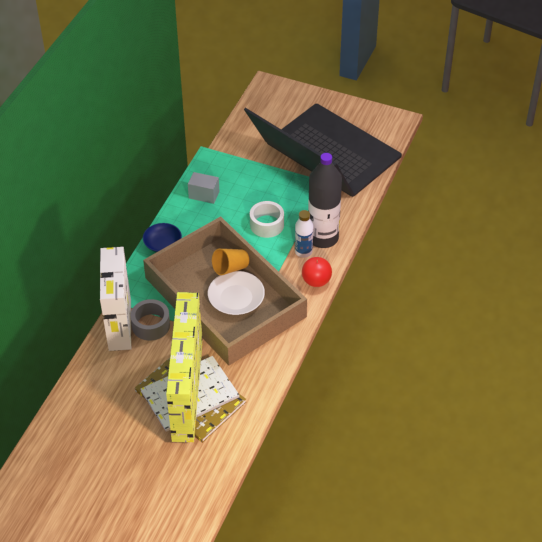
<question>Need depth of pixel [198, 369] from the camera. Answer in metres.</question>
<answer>3.1 meters</answer>
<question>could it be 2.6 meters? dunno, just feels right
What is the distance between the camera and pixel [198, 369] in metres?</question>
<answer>3.1 meters</answer>
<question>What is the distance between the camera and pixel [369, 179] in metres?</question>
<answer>3.7 meters</answer>
